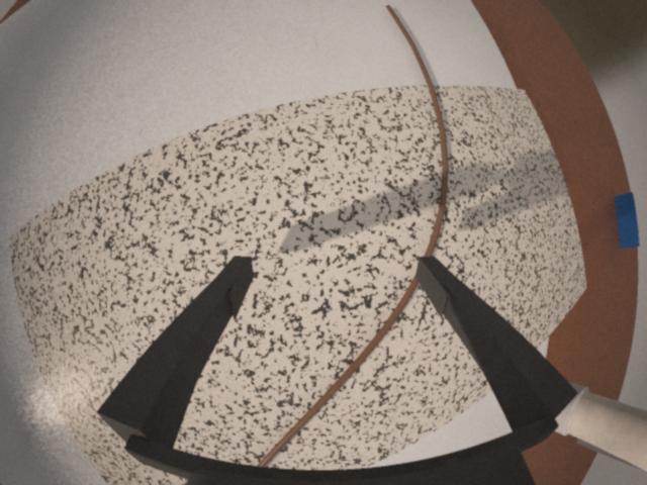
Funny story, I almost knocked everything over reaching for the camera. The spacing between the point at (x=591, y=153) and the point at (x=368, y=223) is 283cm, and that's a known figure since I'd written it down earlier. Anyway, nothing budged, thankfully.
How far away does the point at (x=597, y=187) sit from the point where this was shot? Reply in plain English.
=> That's 129.7cm.
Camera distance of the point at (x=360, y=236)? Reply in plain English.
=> Depth: 18.1cm.
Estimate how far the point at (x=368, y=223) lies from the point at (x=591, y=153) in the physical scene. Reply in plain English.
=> 283cm, as you mentioned.
